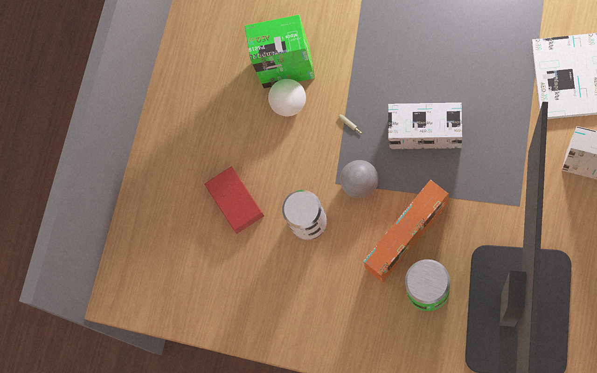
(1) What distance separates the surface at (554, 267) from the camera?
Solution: 222cm.
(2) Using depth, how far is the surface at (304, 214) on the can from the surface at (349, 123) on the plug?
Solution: 23cm.
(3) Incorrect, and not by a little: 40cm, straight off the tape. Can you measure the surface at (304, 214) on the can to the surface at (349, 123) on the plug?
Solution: 40cm.
